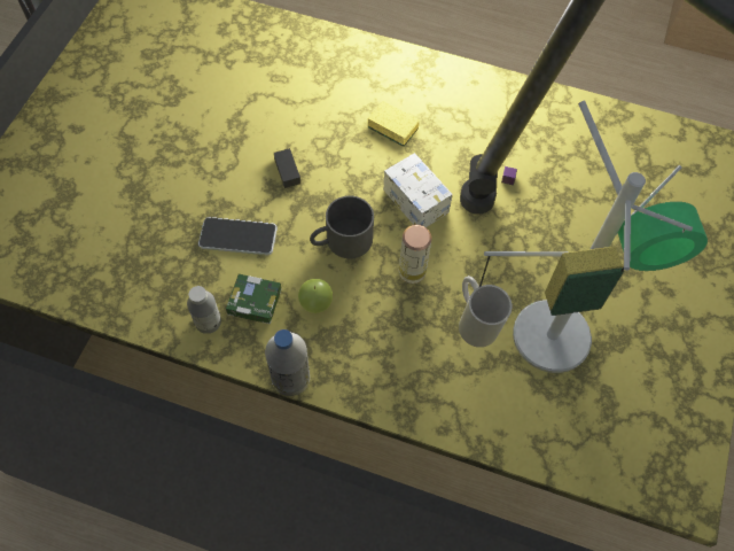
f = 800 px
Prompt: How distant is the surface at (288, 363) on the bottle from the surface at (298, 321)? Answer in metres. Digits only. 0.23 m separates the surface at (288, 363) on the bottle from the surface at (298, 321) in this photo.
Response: 0.23

